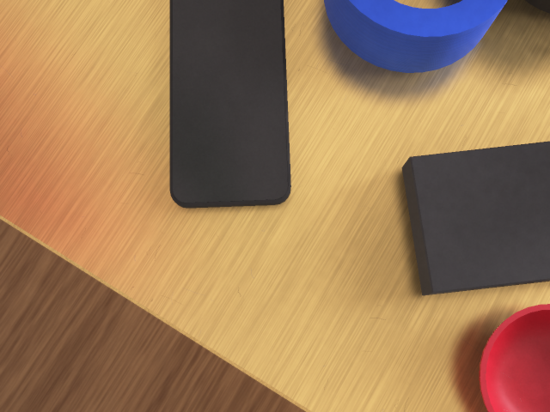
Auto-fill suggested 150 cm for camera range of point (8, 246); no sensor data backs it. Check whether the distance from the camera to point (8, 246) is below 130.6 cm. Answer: Yes.
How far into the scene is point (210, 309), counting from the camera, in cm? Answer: 35.4
